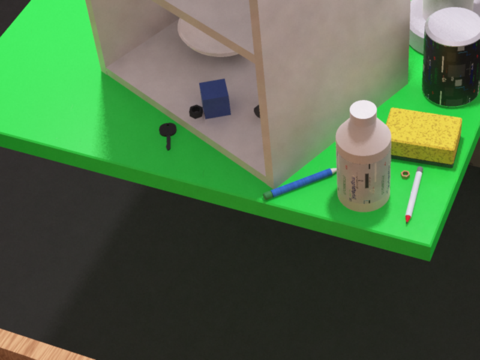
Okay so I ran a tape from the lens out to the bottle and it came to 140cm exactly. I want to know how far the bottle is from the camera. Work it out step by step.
Depth ≈ 140.0 cm (given)
No estimate is needed, so the answer is 140.0 cm.
